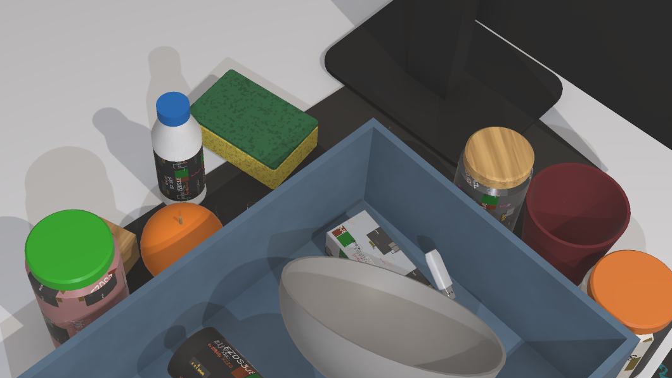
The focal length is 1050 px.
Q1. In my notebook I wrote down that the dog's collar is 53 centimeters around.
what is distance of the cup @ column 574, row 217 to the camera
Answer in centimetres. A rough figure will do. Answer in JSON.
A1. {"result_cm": 100}

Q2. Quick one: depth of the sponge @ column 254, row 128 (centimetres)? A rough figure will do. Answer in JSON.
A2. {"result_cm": 104}

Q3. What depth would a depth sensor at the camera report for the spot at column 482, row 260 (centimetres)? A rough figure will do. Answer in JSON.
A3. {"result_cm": 93}

